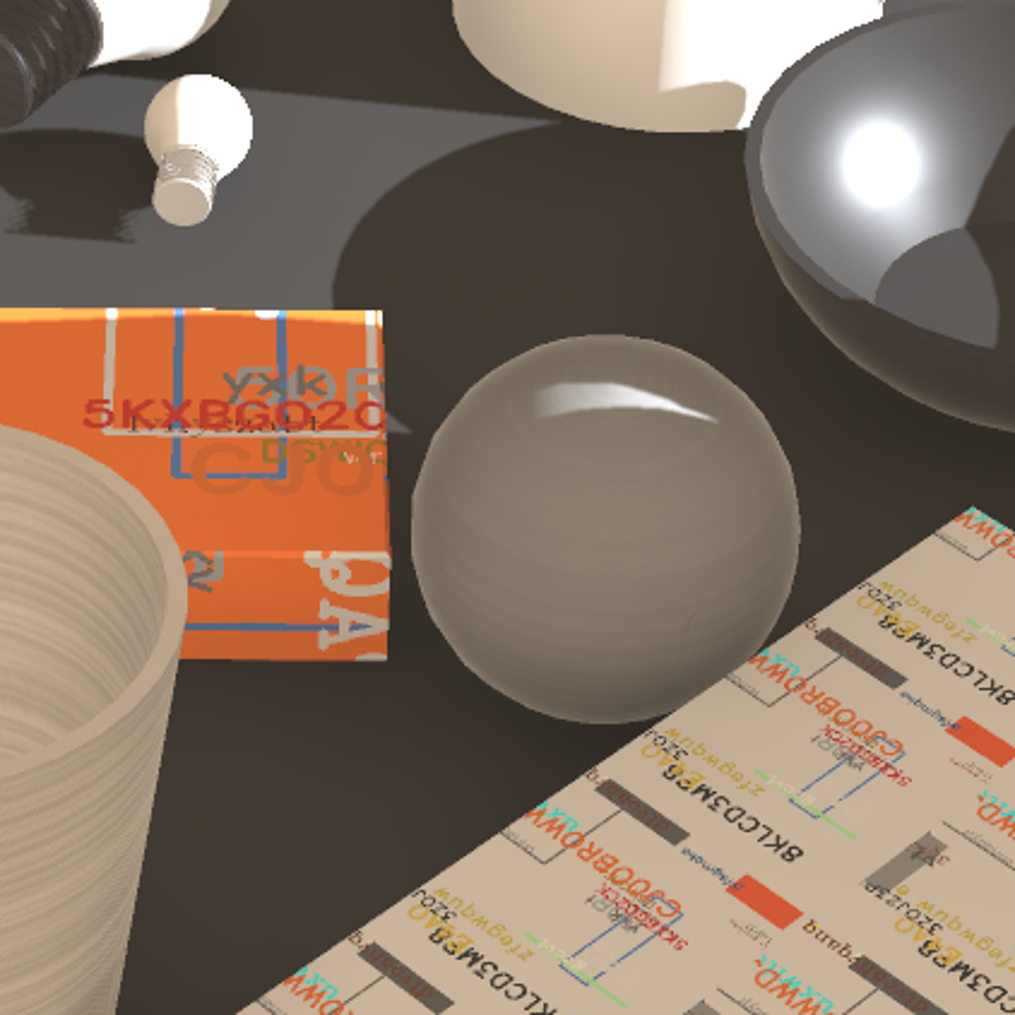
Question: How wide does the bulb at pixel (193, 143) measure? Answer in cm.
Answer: 2 cm

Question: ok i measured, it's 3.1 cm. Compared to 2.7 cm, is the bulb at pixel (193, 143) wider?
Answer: yes

